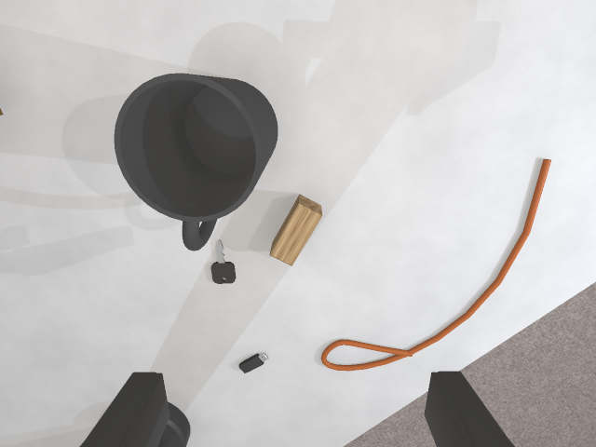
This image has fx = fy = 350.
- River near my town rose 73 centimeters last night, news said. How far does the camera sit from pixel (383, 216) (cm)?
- About 30 centimeters
